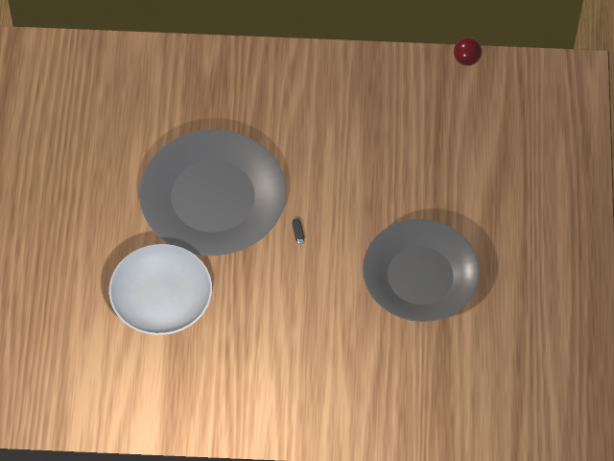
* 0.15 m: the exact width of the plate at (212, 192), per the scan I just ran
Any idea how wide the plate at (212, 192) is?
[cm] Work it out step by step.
Actual span ~ 15.0 cm, as given
So the width is 15.0 cm.
